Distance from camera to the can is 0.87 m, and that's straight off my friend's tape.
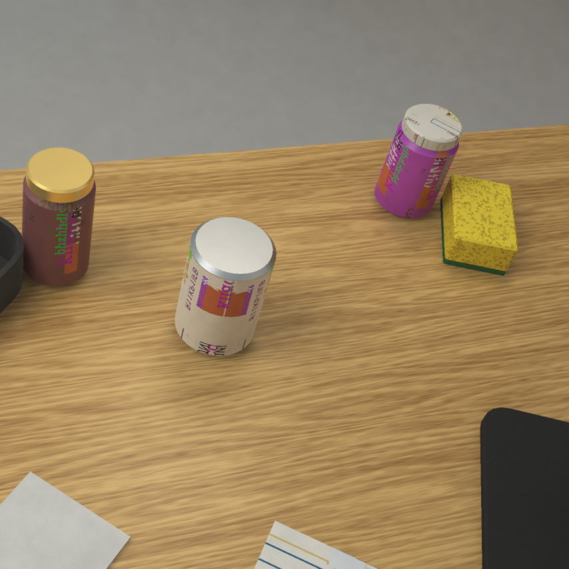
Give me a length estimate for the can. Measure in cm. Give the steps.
Distance from the camera ≈ 87.0 cm, as given
Edge pixels: (211, 355), (239, 219)
Span in the image = √((239 − 211)² + (355 − 219)²) = 139 px
Focal length ≈ 1000 px
True span = distance from the camera × span in the image ÷ focal length = 87.0 × 139 ÷ 1000 = 12.1 cm
